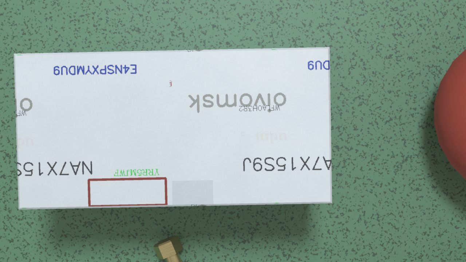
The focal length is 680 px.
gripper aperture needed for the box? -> Around 66 millimetres.
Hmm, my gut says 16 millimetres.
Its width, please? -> Around 66 millimetres.
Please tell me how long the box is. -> Around 132 millimetres.
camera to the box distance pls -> Around 285 millimetres.
